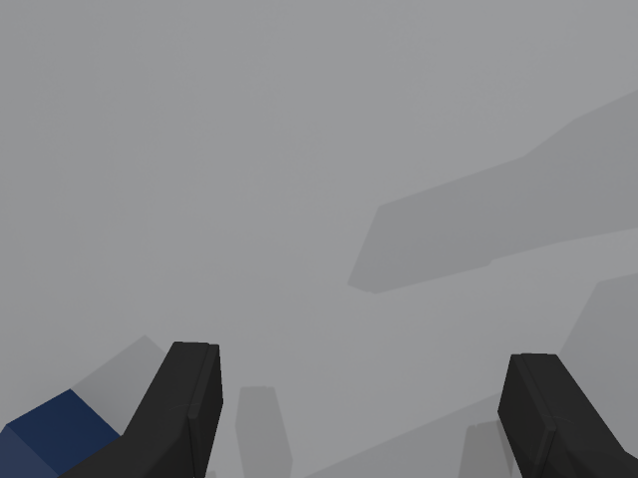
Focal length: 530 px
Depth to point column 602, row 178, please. Approximately 117mm.
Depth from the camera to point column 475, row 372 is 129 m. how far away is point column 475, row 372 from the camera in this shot I think there's been a mix-up: it looks like 129mm, not 129 m.
